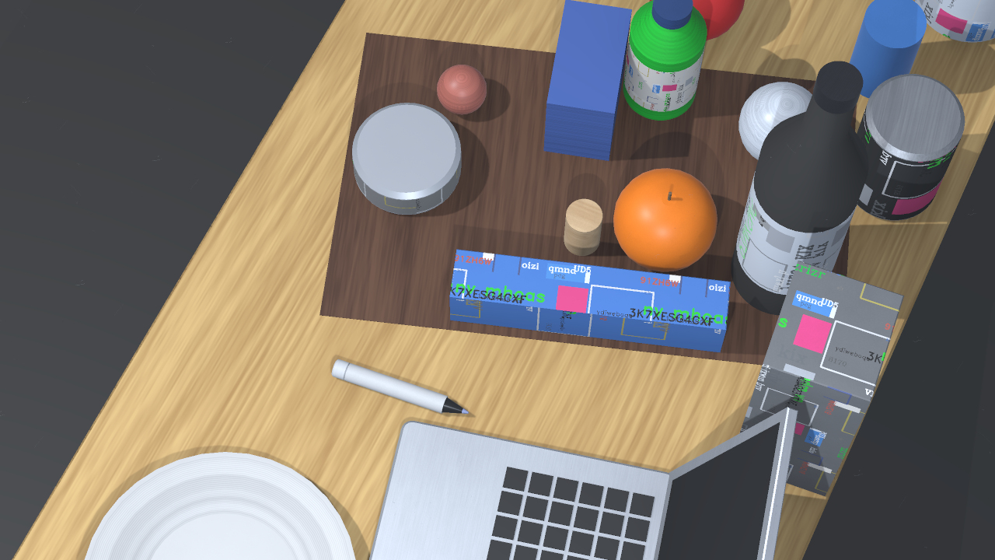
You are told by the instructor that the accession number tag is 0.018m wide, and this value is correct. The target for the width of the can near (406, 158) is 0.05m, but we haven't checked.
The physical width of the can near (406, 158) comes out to 0.08m.
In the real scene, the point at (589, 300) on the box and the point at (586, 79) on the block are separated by 0.17m, point to point.
